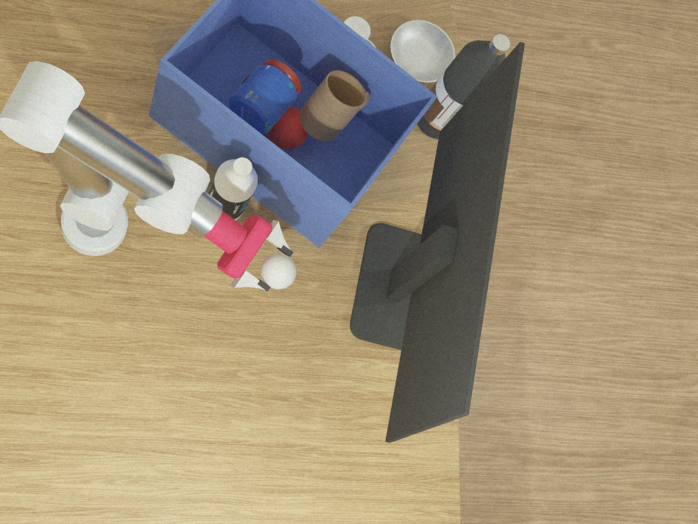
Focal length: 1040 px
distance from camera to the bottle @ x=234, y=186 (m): 1.68
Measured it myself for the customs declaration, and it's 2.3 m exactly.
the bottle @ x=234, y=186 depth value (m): 2.3
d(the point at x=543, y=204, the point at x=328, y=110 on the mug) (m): 1.57
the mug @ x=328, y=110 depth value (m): 2.42
